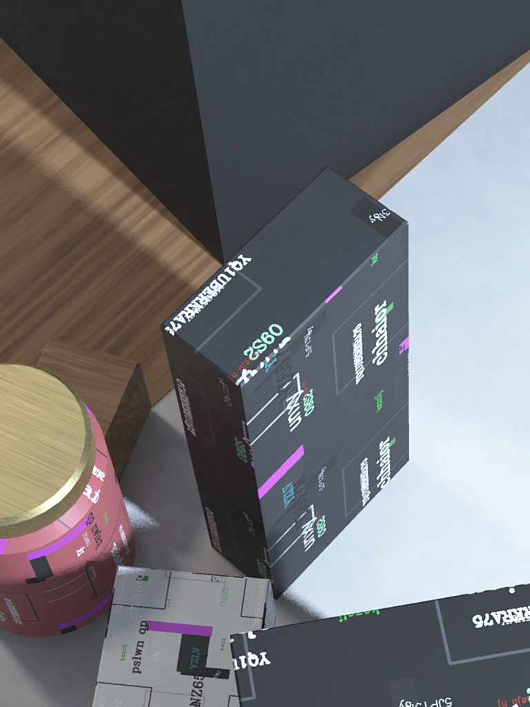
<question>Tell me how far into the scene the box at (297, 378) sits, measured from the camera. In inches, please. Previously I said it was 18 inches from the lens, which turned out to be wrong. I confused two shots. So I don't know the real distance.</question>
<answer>24.6</answer>
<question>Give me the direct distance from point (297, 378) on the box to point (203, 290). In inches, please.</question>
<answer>1.8</answer>
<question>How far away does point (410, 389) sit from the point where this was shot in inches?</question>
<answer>31.1</answer>
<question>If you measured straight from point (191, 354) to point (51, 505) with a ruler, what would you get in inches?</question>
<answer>3.6</answer>
